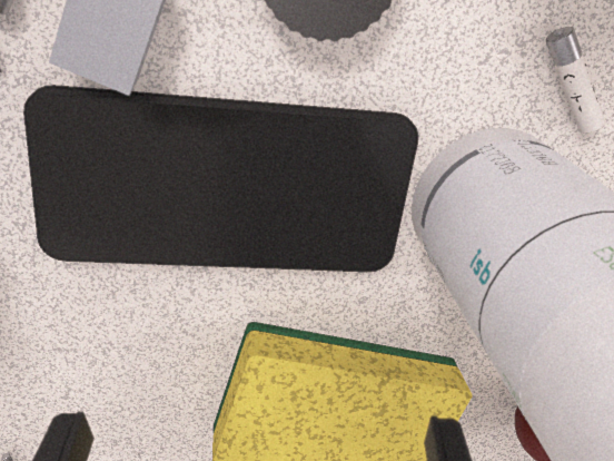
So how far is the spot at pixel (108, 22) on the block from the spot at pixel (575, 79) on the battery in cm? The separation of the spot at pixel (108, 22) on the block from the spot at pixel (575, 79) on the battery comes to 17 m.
I think there's been a mix-up: it looks like 17cm, not 17 m.

